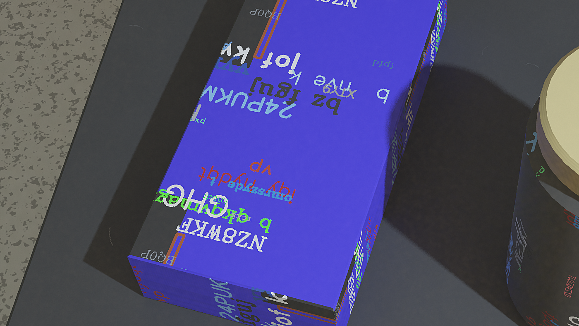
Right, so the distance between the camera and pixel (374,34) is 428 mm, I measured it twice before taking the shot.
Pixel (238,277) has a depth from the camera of 376 mm.
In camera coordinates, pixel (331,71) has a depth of 420 mm.
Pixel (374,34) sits 428 mm from the camera.
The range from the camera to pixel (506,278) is 395 mm.
